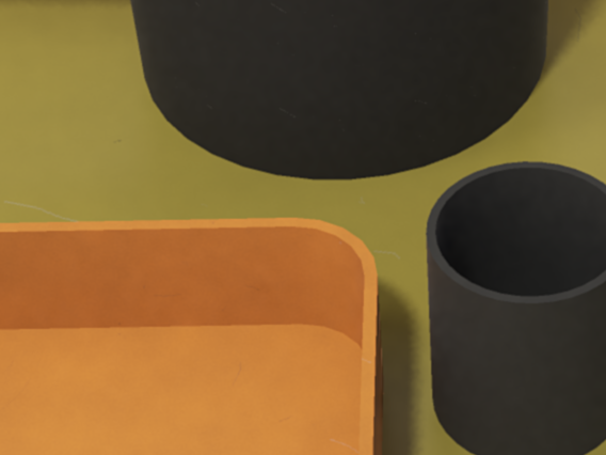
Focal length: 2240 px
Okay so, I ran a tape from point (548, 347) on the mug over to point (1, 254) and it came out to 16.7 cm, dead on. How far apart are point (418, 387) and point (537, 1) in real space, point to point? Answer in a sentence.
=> I get 14.5 cm.
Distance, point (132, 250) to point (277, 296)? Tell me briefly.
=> 4.5 cm
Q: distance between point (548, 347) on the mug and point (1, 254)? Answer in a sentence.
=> It's 16.7 cm, as stated.
